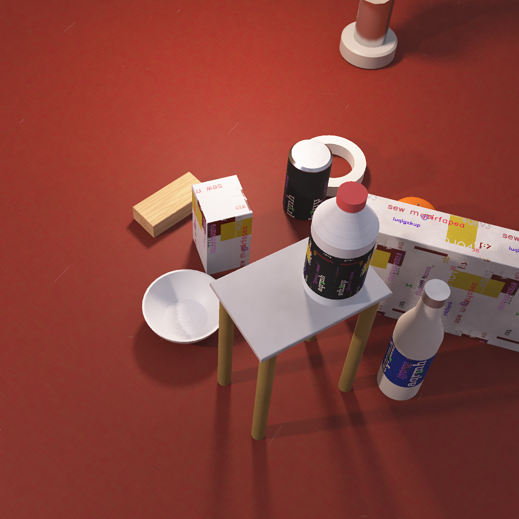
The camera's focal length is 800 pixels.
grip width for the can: 6.3 centimeters
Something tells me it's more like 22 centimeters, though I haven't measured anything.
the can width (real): 6.3 centimeters
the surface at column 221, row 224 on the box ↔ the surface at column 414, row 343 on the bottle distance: 31.3 centimeters
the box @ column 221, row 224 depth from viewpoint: 110.4 centimeters
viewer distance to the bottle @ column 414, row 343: 97.5 centimeters
